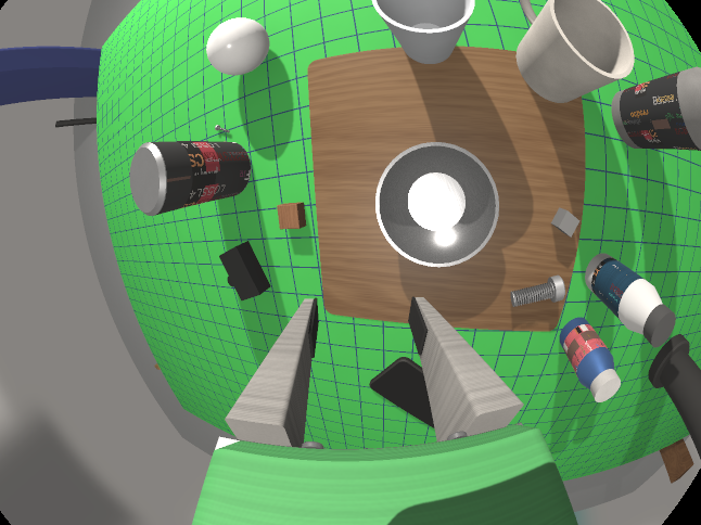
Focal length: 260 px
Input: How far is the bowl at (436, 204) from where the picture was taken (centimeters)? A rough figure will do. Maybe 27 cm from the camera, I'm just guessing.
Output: Roughly 22 cm.
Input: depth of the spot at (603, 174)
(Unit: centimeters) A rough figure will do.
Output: I'd say 16 cm.
